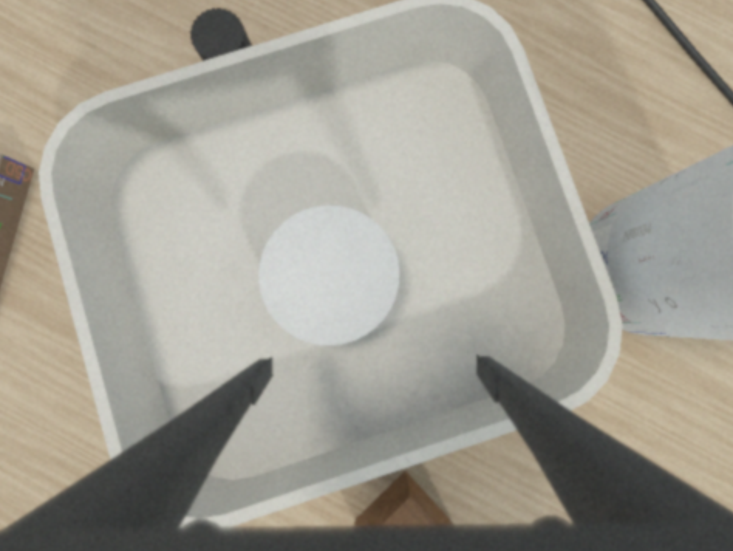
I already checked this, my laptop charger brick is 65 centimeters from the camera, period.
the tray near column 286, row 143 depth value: 22.7 centimeters
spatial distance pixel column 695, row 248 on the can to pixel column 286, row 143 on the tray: 17.4 centimeters
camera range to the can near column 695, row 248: 13.7 centimeters
